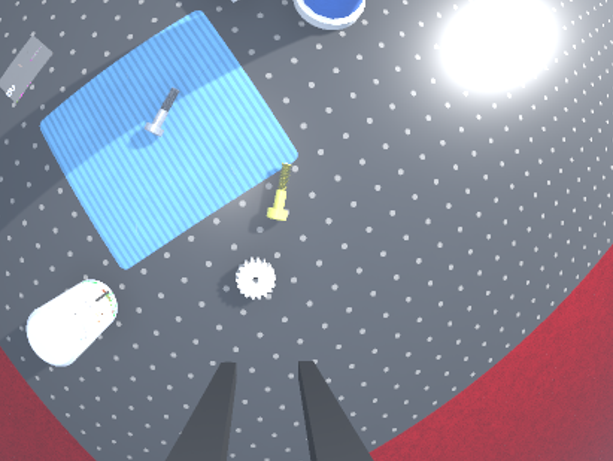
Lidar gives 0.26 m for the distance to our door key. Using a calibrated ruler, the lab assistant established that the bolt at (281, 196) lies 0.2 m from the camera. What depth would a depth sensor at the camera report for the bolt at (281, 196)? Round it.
0.2 m
